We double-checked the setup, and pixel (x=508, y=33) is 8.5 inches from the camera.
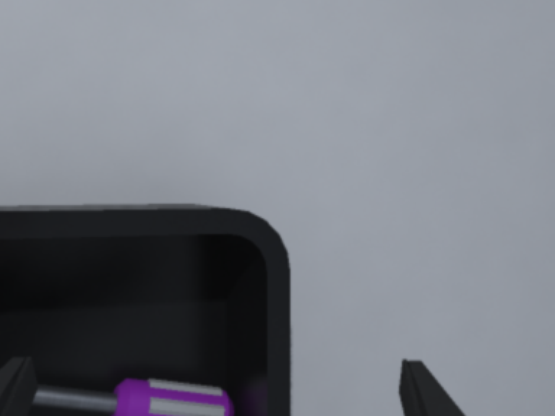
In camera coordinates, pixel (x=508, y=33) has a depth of 8.5 inches.
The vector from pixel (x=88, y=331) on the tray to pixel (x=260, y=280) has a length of 1.9 inches.
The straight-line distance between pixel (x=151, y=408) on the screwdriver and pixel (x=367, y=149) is 3.6 inches.
